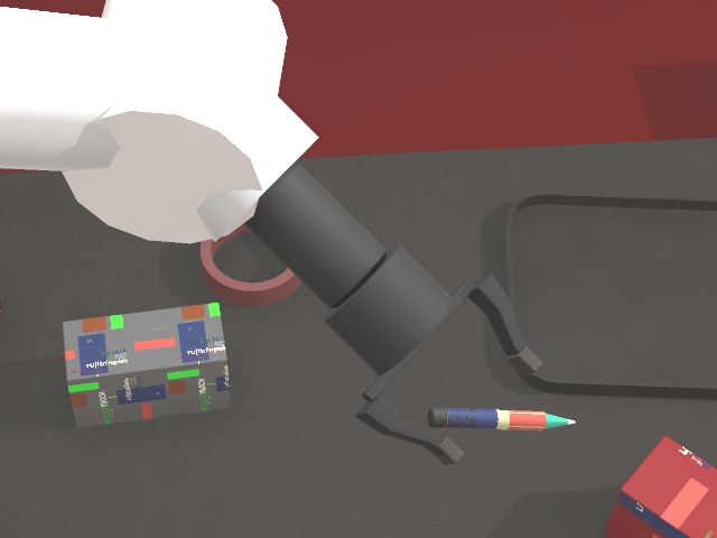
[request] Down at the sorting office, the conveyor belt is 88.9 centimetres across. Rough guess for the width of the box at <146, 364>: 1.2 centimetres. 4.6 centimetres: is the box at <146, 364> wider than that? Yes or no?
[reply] yes
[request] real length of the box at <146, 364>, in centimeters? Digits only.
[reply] 12.8
